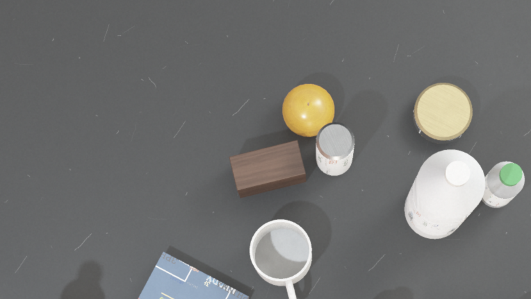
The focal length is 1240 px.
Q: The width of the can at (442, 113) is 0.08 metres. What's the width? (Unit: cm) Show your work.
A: Actual size = 8.0 cm (as stated)
There's nothing to calculate: the width is 8.0 cm.
